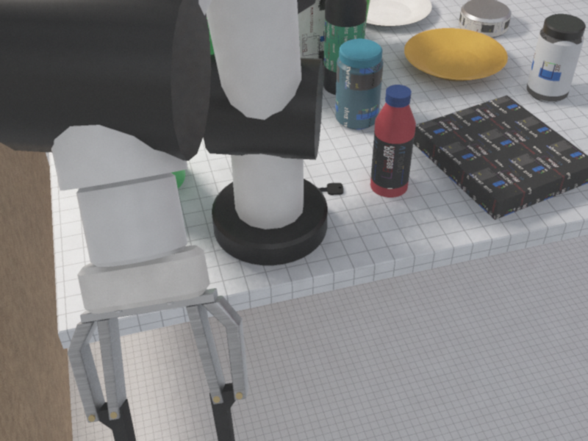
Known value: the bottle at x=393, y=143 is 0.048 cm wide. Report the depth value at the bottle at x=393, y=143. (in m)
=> Roughly 0.874 metres from the viewpoint.
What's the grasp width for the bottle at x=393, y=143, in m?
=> 0.048 cm can't be right. It looks like about 0.048 metres.
